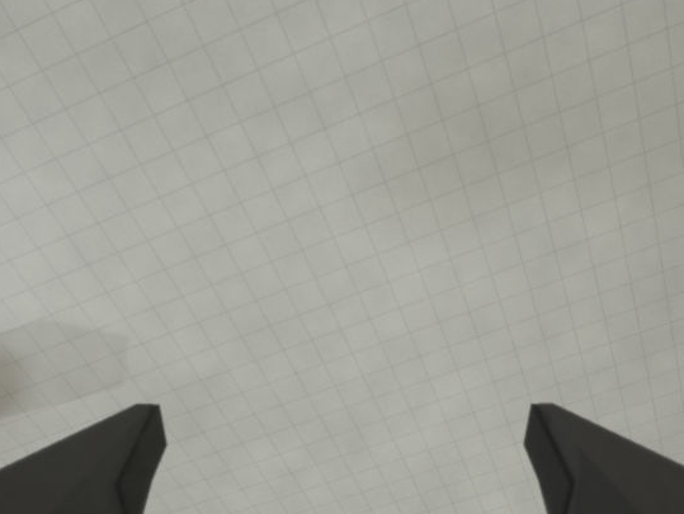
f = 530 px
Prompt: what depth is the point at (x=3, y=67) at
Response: 168 millimeters

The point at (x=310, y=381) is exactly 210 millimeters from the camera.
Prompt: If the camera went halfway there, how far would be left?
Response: 105 millimeters

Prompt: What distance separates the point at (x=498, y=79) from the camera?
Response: 165 millimeters

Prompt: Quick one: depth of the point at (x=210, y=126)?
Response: 169 millimeters

